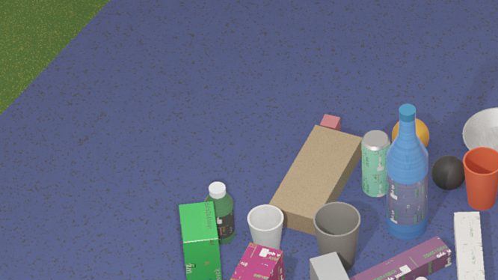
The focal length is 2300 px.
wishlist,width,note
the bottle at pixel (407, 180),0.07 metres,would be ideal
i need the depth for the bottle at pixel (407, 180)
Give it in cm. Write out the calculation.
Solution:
Real size ≈ 7.3 cm
Edge pixels: (386, 172), (427, 172)
Size in pixels = 427 - 386 = 41 px
Distance = focal length × real size / size in pixels = 2300 × 7.3 / 41 = 409.5 cm
